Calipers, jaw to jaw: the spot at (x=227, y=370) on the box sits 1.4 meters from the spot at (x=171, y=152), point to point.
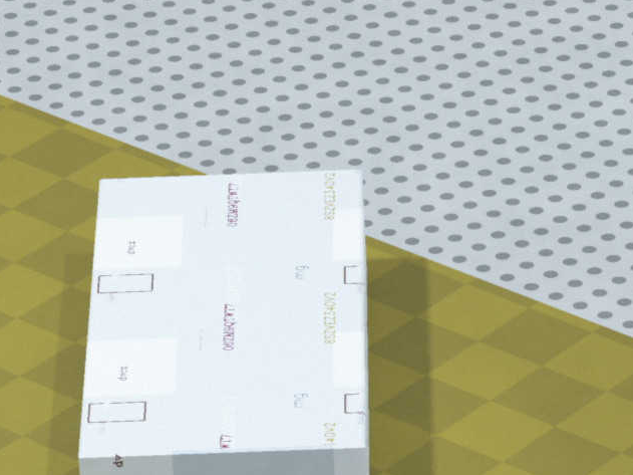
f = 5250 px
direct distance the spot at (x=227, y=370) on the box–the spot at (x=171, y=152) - 1.4 meters
